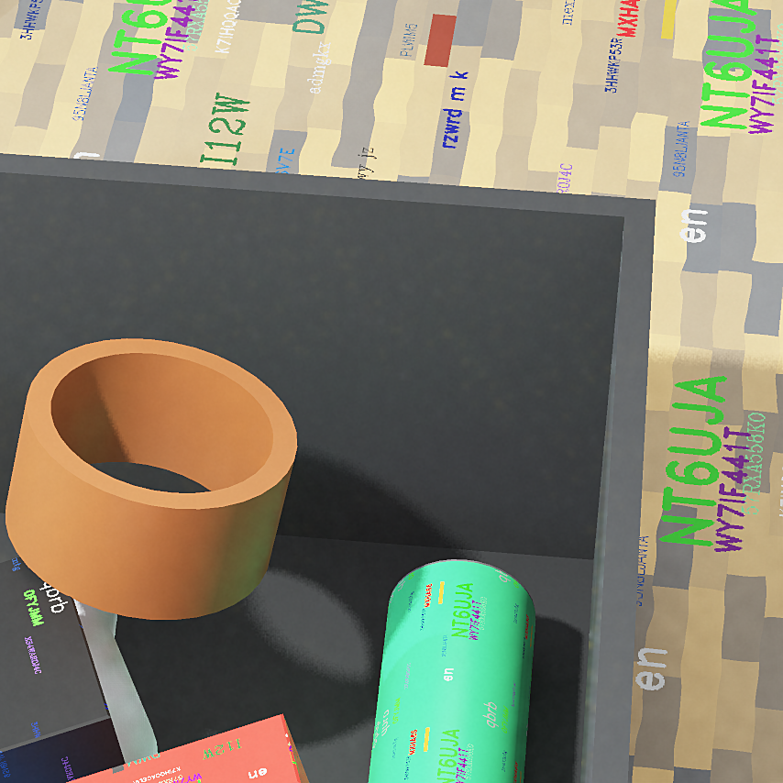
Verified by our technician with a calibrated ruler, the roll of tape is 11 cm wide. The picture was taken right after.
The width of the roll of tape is 11 cm.
